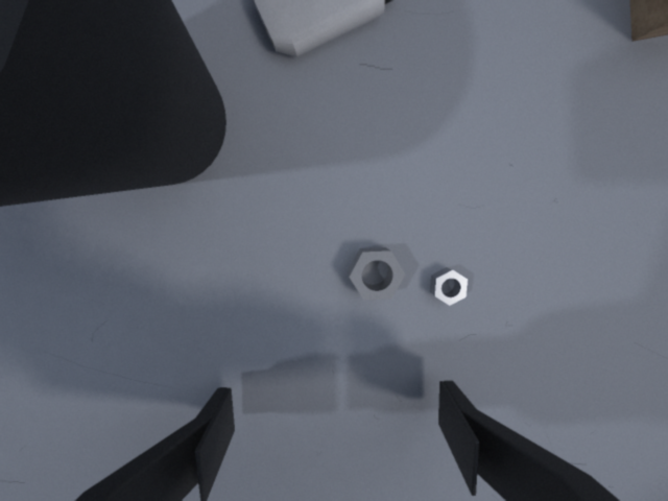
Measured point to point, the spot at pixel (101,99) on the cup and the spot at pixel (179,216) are 8.9 cm apart.
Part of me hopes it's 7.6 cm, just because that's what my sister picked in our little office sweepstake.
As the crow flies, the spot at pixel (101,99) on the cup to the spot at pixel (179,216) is 8.9 cm.
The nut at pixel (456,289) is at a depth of 13.7 cm.
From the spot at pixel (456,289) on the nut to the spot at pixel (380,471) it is 9.2 cm.
